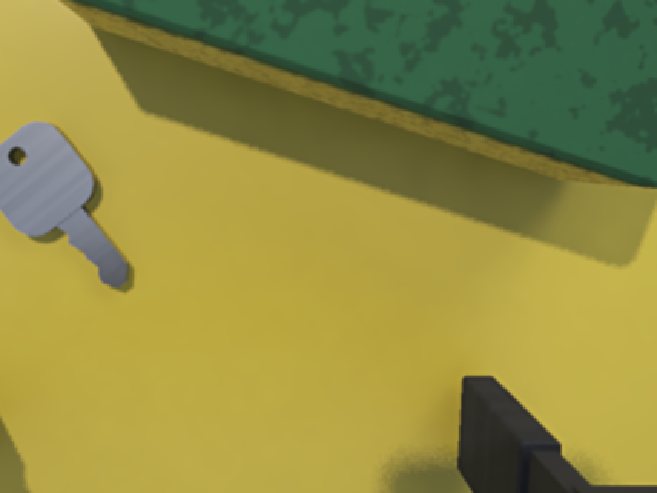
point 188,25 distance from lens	9.1 centimetres
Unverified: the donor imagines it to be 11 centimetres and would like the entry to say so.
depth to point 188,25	9.1 centimetres
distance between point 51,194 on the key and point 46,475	6.5 centimetres
